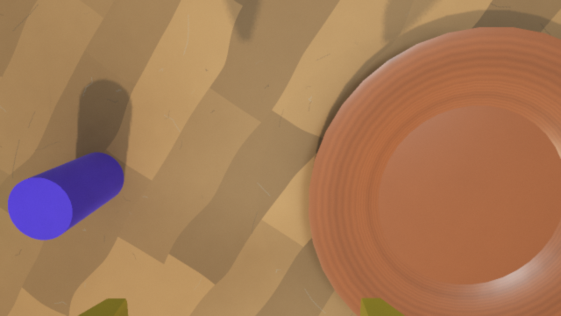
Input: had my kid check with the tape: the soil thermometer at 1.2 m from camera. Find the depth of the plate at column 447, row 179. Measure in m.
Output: 0.238 m
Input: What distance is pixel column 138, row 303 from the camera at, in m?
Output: 0.261 m
